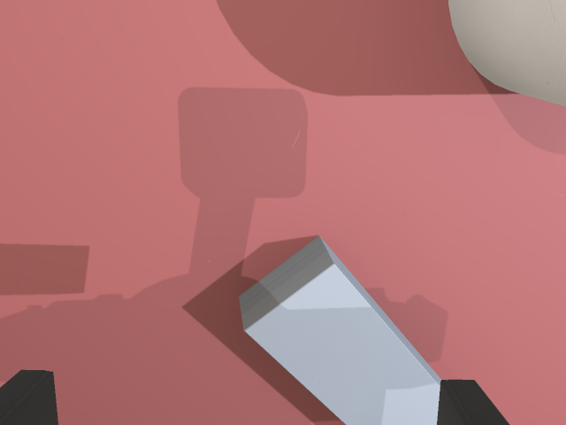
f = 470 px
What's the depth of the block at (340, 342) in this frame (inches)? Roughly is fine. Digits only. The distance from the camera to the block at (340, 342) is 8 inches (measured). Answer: 8
